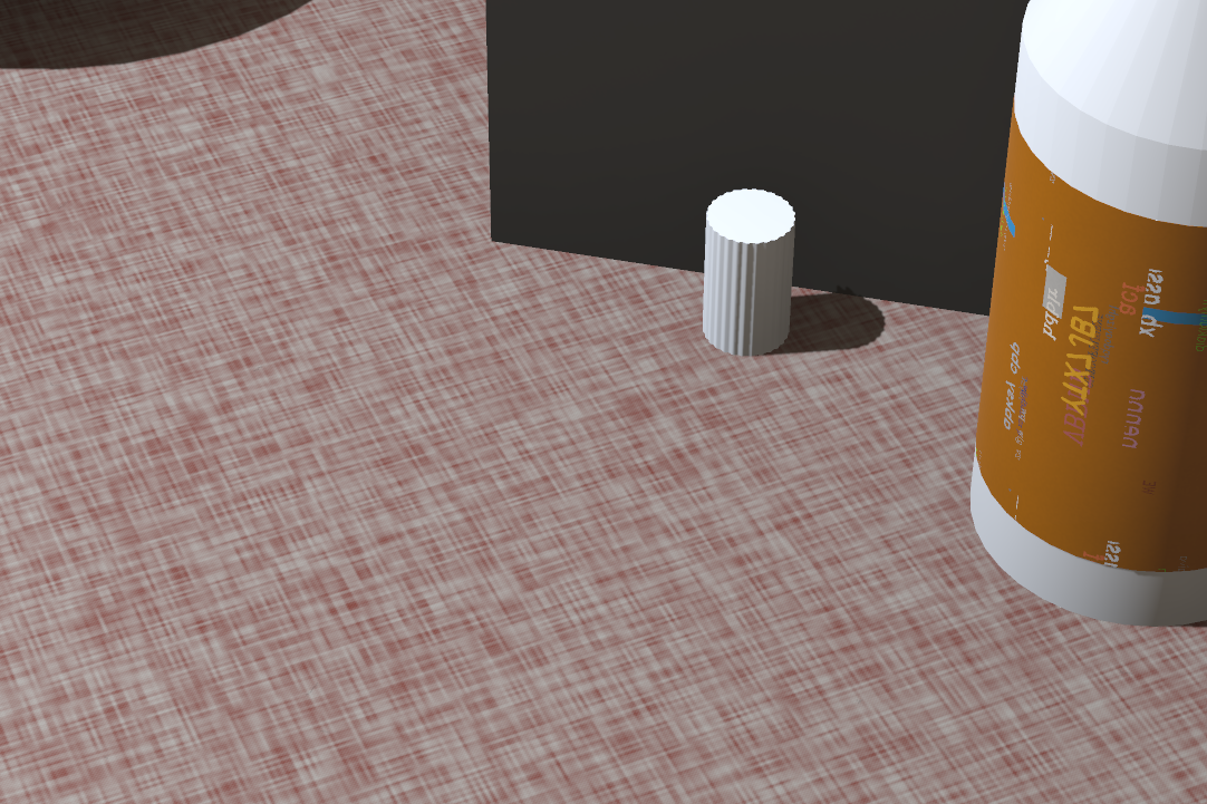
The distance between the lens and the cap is 65.5 centimetres.
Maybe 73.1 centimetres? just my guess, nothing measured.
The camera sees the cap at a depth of 65.5 centimetres.
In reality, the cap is 1.9 centimetres wide.
